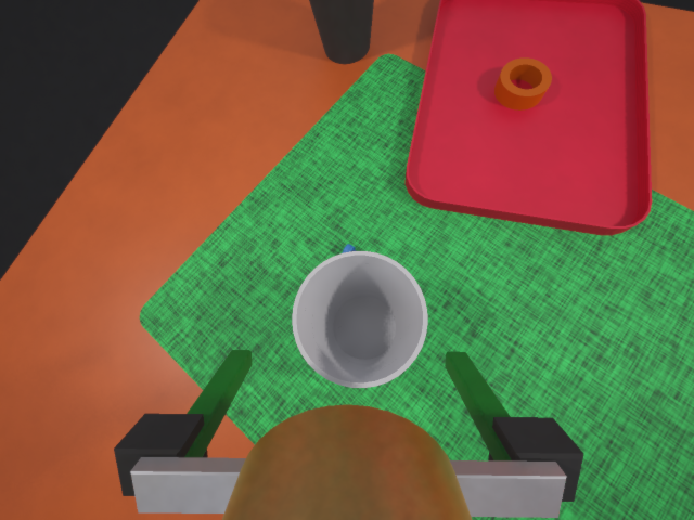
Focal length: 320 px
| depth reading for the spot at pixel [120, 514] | 26.9 centimetres. |
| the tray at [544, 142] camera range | 32.7 centimetres. |
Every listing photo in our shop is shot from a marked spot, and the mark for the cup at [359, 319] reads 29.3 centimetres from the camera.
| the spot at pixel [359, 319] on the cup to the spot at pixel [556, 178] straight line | 23.8 centimetres. |
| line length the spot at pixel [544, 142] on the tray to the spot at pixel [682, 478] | 30.1 centimetres. |
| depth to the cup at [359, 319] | 29.3 centimetres. |
